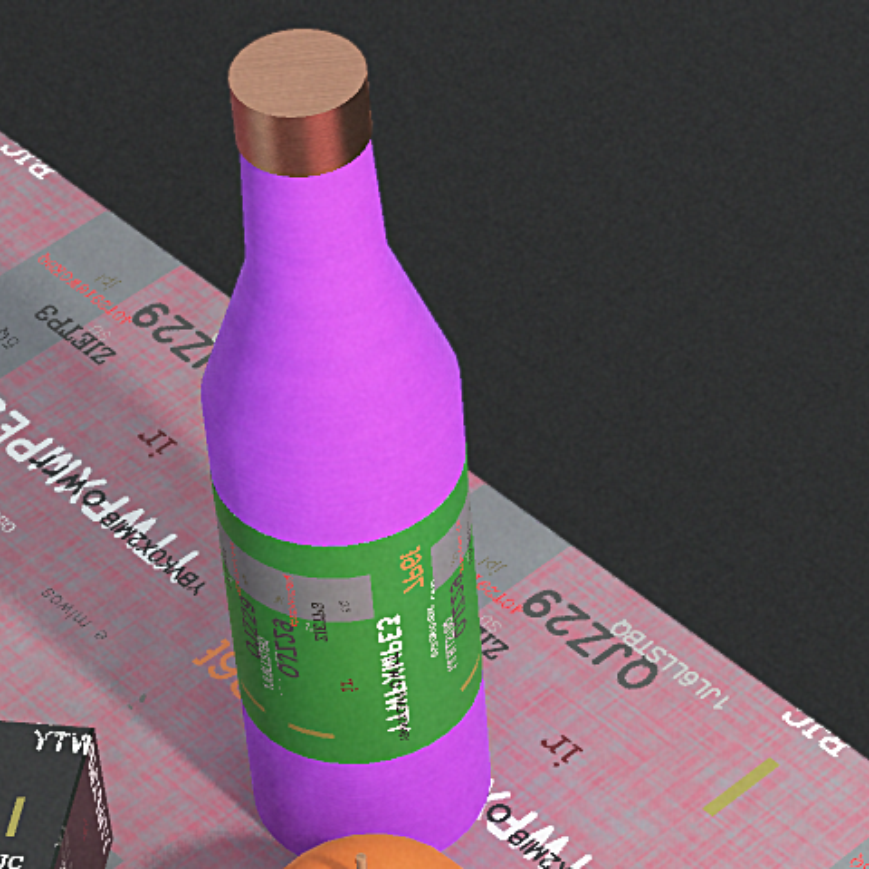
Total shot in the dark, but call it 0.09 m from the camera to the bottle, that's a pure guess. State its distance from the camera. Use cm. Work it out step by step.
Real span ~ 5.9 cm
Edge pixels: (209, 453), (463, 431)
Span in the image = sqrt((463 - 209)**2 + (453 - 431)**2) = 255 px
Focal length ~ 4540 px
Depth = focal length * real span / span in the image = 4540 * 5.9 / 255 = 105.0 cm
